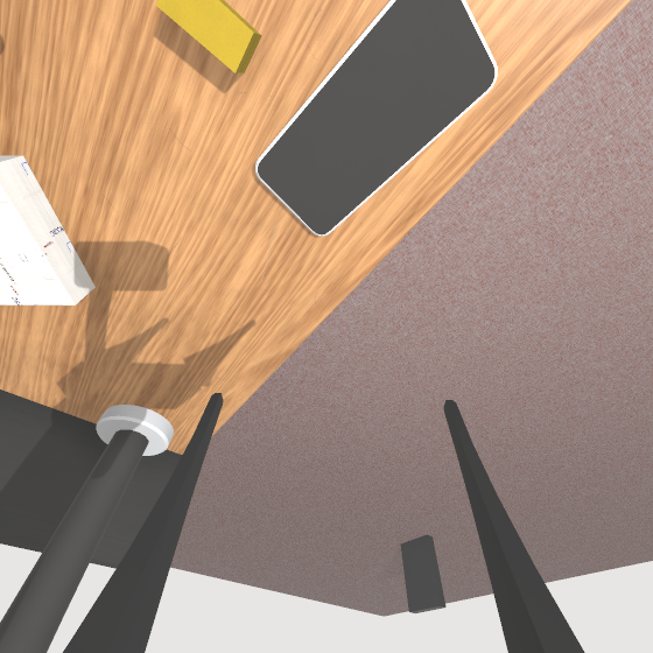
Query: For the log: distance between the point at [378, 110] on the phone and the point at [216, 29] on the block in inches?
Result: I'd say 3.8 in.
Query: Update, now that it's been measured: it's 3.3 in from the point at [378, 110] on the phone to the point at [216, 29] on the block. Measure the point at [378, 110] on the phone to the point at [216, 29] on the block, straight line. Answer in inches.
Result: It's 3.3 in.
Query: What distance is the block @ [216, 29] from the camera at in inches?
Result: The depth is 5.7 in.
